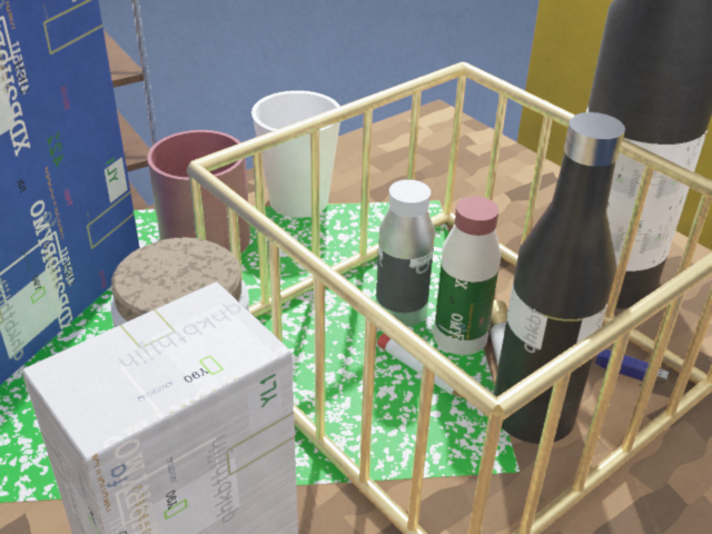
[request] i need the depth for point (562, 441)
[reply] Roughly 59 centimeters
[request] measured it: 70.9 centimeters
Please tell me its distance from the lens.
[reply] 70.9 centimeters
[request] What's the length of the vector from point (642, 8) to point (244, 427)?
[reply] Roughly 46.5 centimeters
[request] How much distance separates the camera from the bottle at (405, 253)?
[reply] Roughly 76 centimeters
